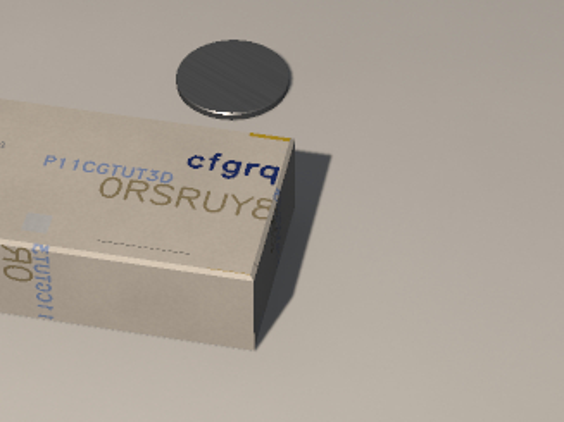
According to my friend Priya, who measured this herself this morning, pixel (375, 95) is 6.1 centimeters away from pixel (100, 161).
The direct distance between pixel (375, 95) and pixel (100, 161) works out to 6.1 centimeters.
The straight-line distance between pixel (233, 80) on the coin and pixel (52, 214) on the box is 6 centimeters.
